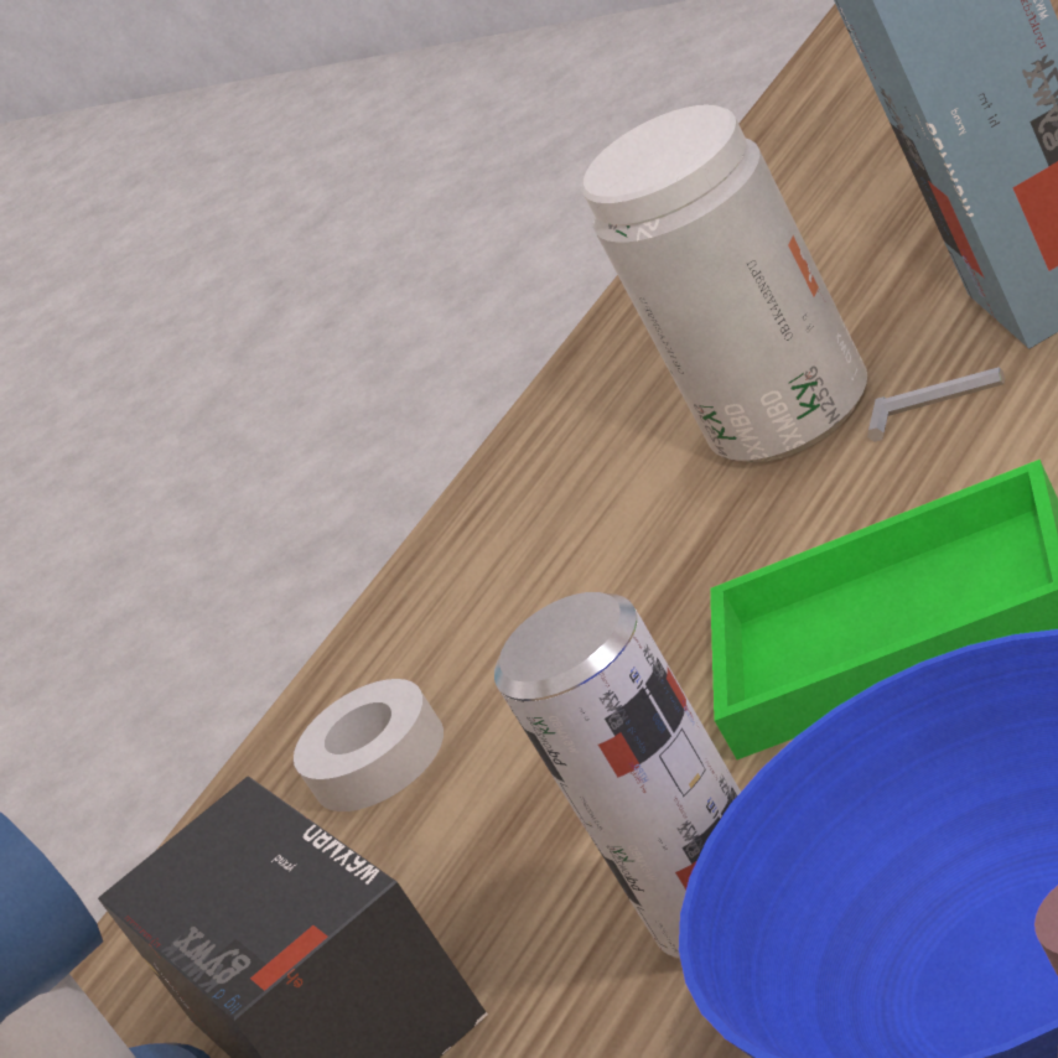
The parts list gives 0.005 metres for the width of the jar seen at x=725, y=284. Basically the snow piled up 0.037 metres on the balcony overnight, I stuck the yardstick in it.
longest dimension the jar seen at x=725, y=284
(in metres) Around 0.16 metres
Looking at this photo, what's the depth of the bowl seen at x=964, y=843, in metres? Around 0.922 metres
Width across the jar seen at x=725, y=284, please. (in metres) Roughly 0.078 metres. The 0.005 metres figure must have the wrong number or unit.
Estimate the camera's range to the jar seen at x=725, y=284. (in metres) Around 1.157 metres
